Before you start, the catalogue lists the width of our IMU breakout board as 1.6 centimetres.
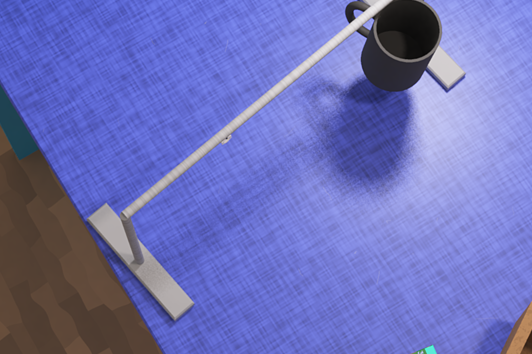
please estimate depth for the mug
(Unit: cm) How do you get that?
Physical span ~ 8.2 cm
Edge pixels: (376, 14), (423, 71)
Apparent span = sqrt((423 - 376)**2 + (71 - 14)**2) = 74 px
Focal length ~ 1580 px
Depth = focal length * physical span / apparent span = 1580 * 8.2 / 74 = 175.1 cm
